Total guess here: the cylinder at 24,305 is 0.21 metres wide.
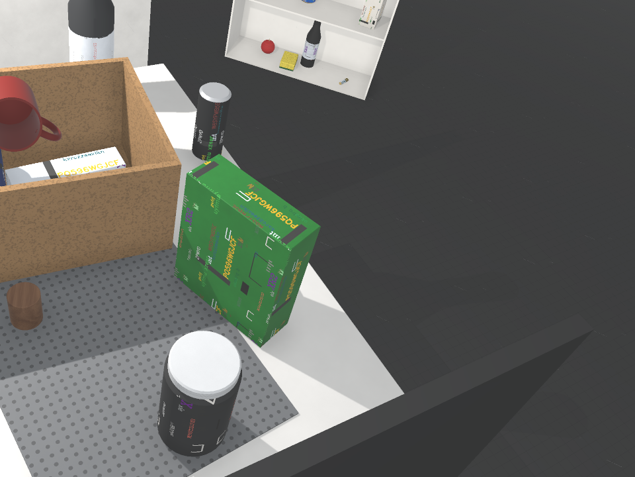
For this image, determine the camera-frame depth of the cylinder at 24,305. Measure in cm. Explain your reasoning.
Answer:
True size ≈ 4.0 cm
Edges: (8, 307), (41, 304)
Size in the image = √((41 − 8)² + (307 − 304)²) = 33 px
Focal length ≈ 670 px
Distance = focal length × true size / size in the image = 670 × 4.0 / 33 = 81.2 cm
